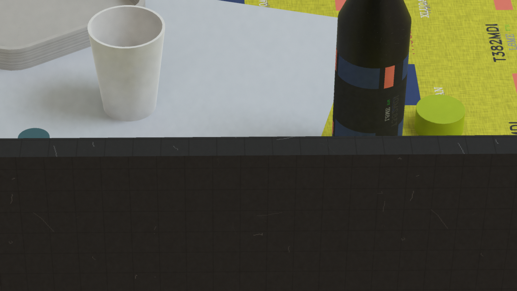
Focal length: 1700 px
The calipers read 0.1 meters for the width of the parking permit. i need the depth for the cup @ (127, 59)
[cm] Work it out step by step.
Actual size ~ 7.5 cm
Endpoints: (95, 69), (161, 56)
Size in pixels = sqrt((161 - 95)**2 + (69 - 56)**2) = 67 px
Depth = focal length * actual size / size in pixels = 1700 * 7.5 / 67 = 190.3 cm
